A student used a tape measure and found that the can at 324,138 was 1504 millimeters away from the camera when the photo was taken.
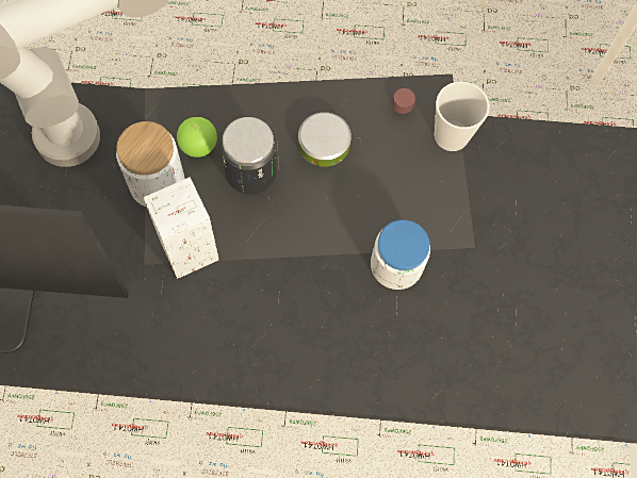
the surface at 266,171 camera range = 1442 millimeters.
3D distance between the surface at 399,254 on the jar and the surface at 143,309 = 402 millimeters.
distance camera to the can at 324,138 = 1504 millimeters.
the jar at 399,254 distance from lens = 1369 millimeters.
